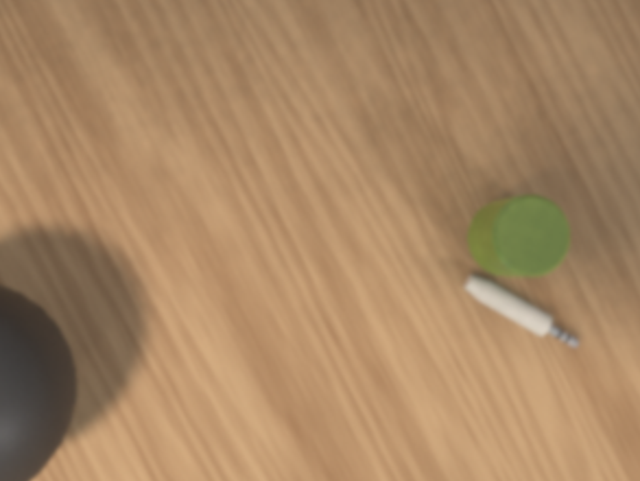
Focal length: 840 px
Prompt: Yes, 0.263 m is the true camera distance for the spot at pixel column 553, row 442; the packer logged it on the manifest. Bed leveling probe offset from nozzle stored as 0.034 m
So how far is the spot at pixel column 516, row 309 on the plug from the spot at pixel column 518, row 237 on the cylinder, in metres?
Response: Straight line: 0.029 m.

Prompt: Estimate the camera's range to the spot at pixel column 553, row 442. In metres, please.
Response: That's 0.263 m.

